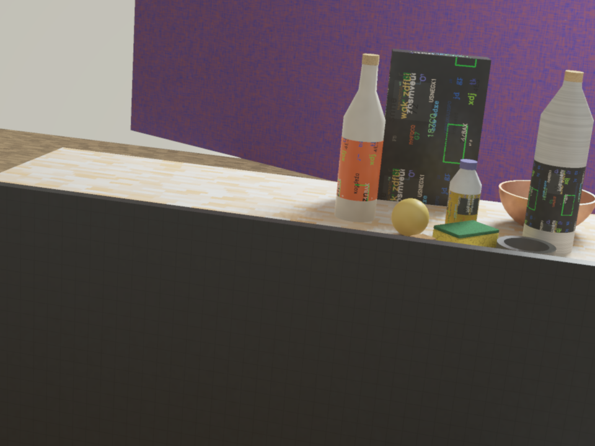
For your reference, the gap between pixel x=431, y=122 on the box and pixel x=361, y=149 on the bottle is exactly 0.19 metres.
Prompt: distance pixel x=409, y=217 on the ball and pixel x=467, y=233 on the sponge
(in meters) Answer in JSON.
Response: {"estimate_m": 0.09}

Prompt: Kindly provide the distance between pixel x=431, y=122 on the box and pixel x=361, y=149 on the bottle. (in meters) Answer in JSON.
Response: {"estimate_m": 0.19}

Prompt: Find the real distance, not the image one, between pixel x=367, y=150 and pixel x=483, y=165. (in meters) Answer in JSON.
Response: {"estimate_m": 3.18}

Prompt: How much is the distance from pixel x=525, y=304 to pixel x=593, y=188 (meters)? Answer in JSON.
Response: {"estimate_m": 3.33}

